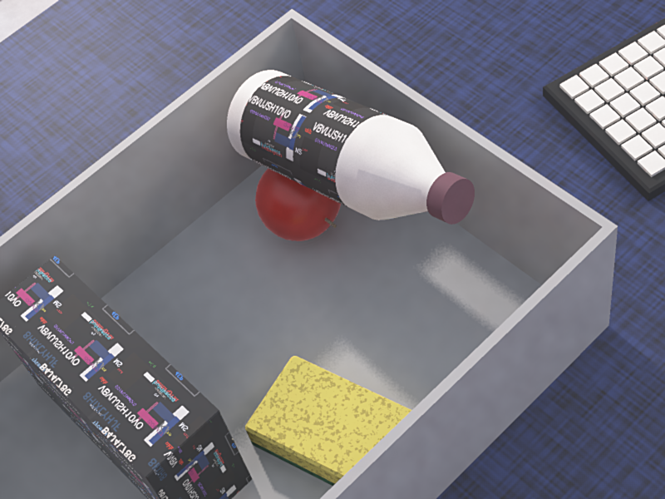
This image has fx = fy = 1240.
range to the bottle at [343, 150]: 791mm
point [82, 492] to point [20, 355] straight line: 102mm
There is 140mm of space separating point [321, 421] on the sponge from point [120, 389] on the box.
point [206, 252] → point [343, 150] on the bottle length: 196mm
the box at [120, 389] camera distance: 775mm
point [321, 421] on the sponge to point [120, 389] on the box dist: 140mm
